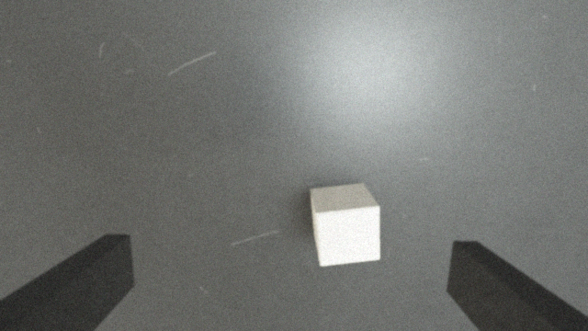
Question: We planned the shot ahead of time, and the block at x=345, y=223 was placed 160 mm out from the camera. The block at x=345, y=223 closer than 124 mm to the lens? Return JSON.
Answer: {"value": false}

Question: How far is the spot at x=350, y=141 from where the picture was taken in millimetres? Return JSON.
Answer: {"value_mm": 181}

